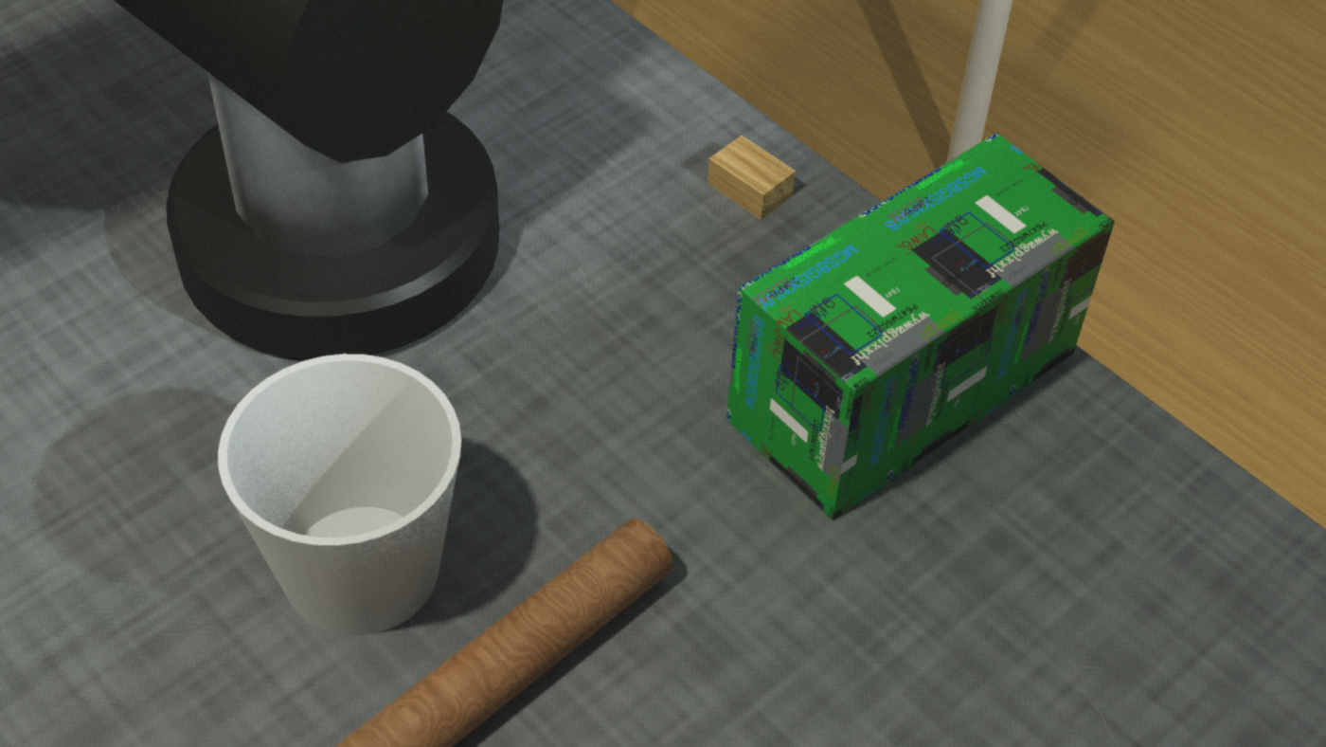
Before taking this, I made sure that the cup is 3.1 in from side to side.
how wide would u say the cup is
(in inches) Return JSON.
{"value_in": 3.1}
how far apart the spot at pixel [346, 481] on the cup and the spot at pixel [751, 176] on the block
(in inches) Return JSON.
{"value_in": 9.3}
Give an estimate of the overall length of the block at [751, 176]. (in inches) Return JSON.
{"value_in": 1.5}
